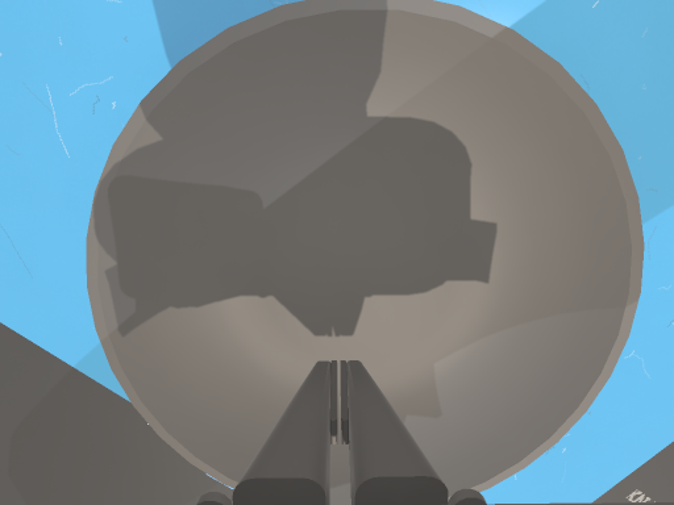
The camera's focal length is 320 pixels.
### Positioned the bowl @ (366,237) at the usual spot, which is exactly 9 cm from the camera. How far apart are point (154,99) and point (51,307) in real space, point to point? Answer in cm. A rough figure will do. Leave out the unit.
8

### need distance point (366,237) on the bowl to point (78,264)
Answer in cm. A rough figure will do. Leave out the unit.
9

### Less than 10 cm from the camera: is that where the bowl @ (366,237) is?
Yes

